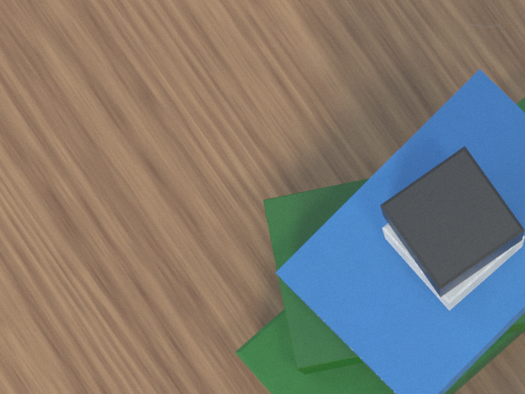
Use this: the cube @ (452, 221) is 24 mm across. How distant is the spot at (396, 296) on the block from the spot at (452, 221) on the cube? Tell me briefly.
Straight line: 51 mm.

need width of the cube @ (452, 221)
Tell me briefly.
24 mm, as you mentioned.

